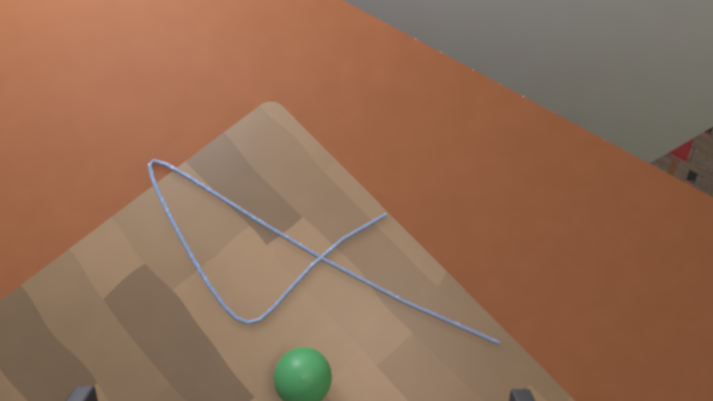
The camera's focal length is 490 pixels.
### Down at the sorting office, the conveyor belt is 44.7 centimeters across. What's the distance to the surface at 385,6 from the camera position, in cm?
Around 74.6 centimeters.

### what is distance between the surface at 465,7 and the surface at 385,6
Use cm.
Around 13.2 centimeters.

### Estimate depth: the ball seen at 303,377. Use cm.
Around 31.9 centimeters.

